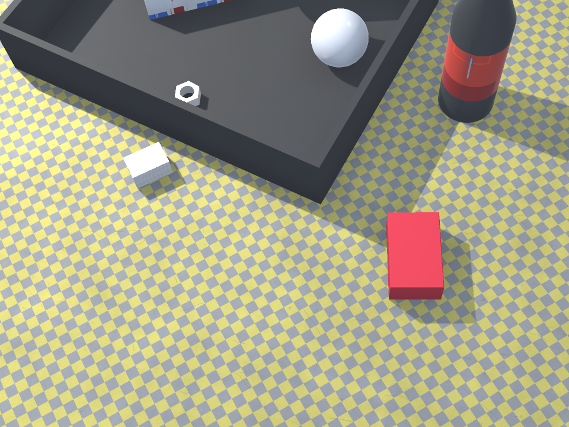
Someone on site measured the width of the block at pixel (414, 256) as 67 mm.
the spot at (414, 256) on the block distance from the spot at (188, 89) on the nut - 414 mm
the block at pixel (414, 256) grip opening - 67 mm
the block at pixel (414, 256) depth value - 1045 mm
